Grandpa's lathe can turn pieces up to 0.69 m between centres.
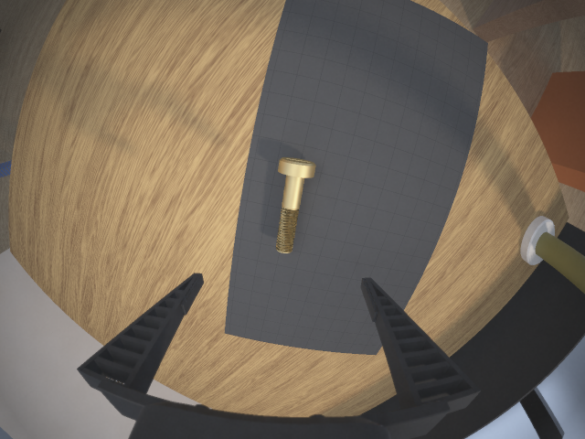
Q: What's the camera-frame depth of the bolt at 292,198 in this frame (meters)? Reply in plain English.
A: In camera coordinates, the bolt at 292,198 has a depth of 0.254 m.
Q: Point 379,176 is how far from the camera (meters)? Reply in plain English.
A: Point 379,176 sits 0.272 m from the camera.
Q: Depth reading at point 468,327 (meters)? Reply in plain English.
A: The range from the camera to point 468,327 is 0.364 m.
